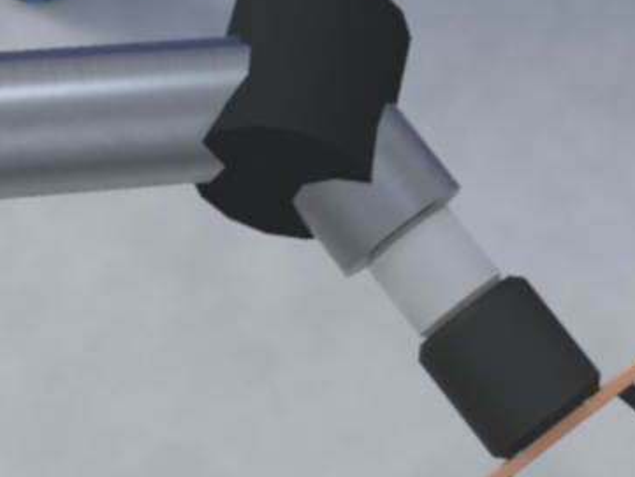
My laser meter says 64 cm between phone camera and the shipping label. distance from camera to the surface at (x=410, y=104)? 125.4 cm
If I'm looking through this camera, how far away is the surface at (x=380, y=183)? 77.3 cm
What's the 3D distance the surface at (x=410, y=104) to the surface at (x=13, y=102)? 53.4 cm
